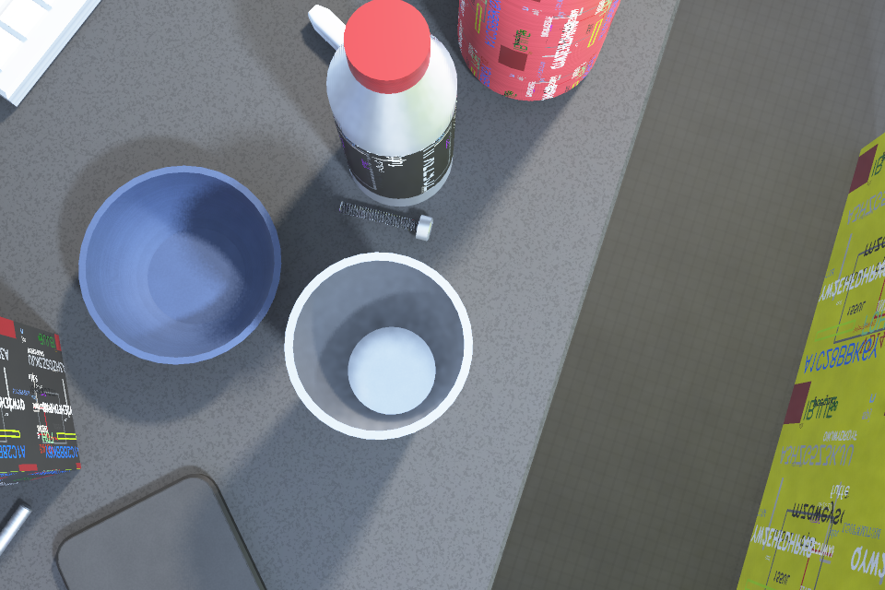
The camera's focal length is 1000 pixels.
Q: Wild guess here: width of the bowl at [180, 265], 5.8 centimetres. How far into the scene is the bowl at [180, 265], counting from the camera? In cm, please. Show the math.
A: Real size ~ 8.8 cm
Edge pixels: (78, 265), (280, 265)
Size in the image = 280 - 78 = 202 px
Distance from the camera = focal length * real size / size in the image = 1000 * 8.8 / 202 = 43.6 cm
